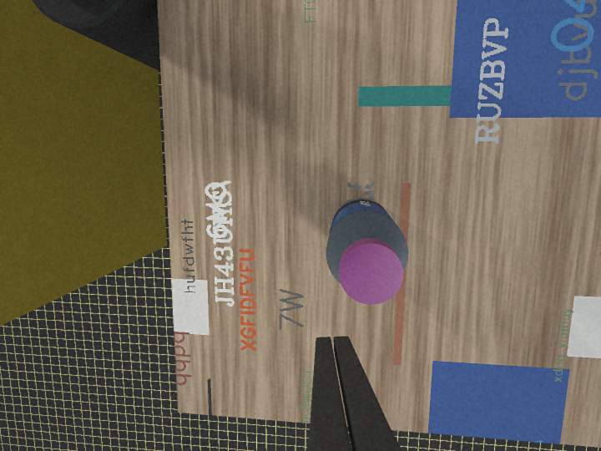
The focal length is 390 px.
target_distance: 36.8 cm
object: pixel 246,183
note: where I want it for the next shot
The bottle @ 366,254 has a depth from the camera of 18.5 cm.
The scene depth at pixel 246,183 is 32.1 cm.
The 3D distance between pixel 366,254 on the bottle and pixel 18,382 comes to 148.6 cm.
